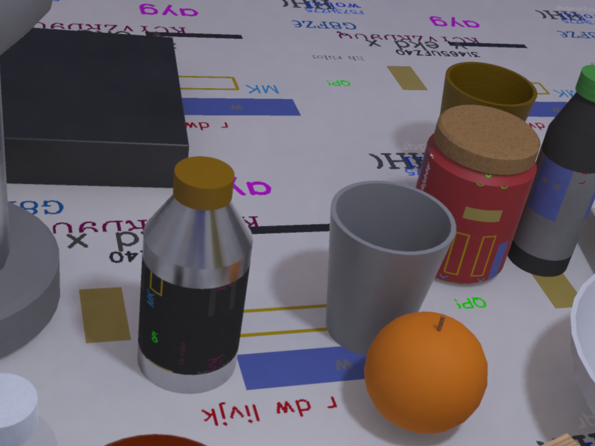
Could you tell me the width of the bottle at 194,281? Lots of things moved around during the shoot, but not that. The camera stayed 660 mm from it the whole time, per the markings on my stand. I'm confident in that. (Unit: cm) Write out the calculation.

Depth ≈ 66.0 cm (from the question)
Edge pixels: (141, 272), (247, 278)
Span in the image = √((247 − 141)² + (278 − 272)²) = 106 px
Focal length ≈ 930 px
Physical span = depth × span in the image / focal length = 66.0 × 106 / 930 = 7.5 cm
